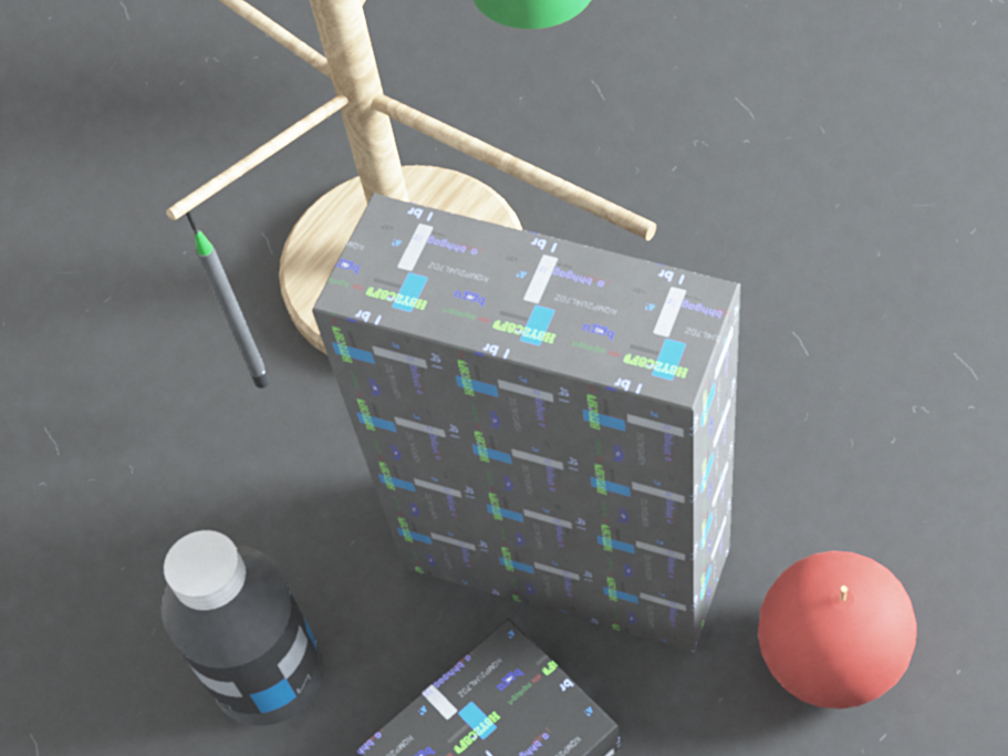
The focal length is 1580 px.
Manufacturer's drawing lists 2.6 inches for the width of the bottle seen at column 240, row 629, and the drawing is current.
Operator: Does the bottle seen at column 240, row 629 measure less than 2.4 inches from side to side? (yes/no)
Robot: no
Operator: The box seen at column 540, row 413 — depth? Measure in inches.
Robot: 30.6 inches
